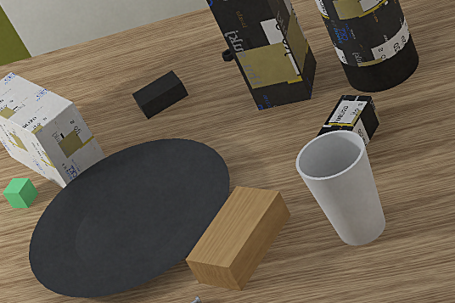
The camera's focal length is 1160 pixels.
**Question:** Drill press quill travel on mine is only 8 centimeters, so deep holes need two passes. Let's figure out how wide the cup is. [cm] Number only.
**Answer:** 6.1

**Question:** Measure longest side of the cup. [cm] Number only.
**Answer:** 11.8

